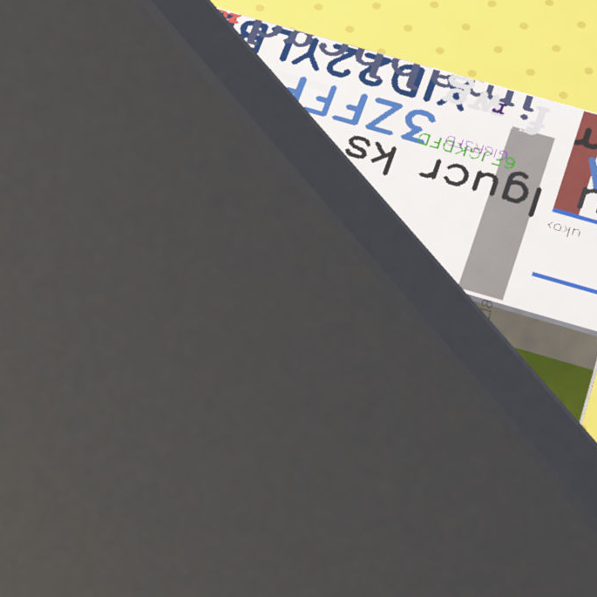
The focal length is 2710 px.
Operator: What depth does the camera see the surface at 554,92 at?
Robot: about 89.8 centimeters
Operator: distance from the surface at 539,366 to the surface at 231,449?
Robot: about 21.3 centimeters
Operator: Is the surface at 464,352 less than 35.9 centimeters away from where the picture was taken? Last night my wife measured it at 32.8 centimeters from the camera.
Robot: yep
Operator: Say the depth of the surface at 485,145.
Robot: about 62.4 centimeters
